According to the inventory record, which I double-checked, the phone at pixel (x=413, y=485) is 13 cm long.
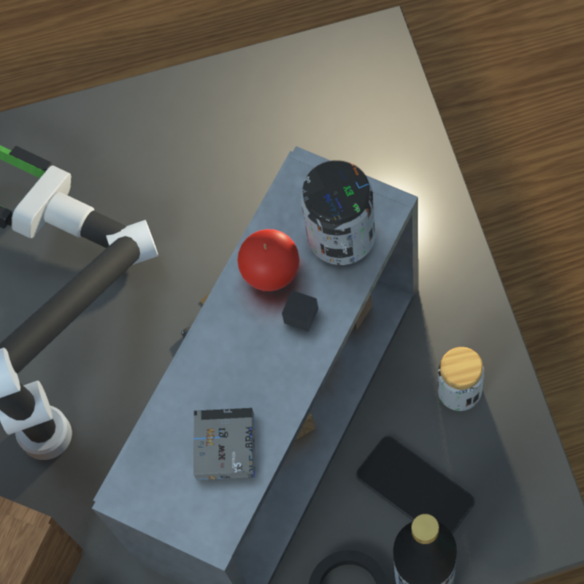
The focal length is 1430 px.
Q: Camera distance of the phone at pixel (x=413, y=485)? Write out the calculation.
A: Real size ~ 13.0 cm (given)
Endpoints: (368, 454), (461, 521)
Apparent size = sqrt((461 - 368)**2 + (521 - 454)**2) = 115 px
Depth = focal length * real size / apparent size = 1430 * 13.0 / 115 = 161.7 cm
